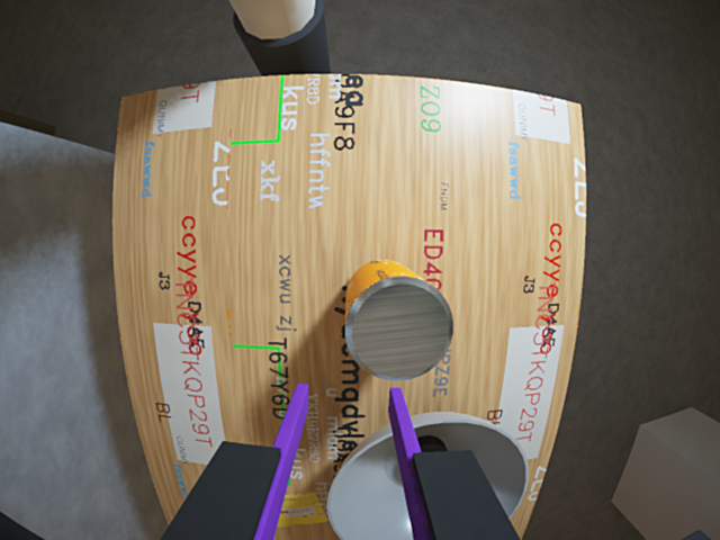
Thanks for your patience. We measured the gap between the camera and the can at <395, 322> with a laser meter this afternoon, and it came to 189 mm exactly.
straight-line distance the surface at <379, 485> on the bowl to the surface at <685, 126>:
1701 mm
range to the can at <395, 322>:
189 mm
